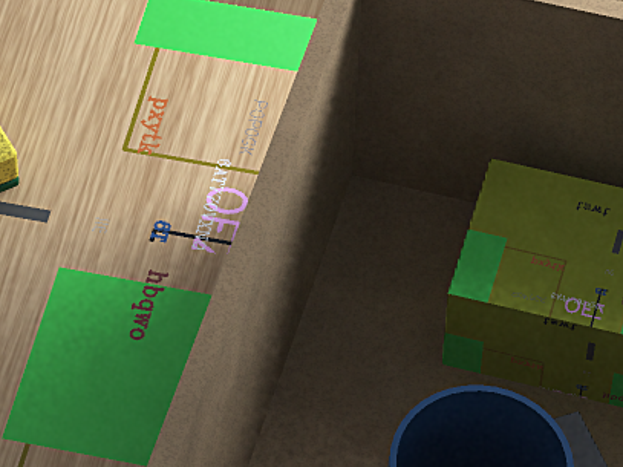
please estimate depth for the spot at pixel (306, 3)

3.02 metres

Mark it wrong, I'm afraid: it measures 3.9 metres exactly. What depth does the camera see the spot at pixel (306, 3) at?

3.9 metres

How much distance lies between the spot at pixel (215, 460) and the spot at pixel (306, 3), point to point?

2.06 metres

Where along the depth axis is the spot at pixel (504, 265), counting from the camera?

2.02 metres

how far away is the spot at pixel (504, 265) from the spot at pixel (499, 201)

0.05 metres

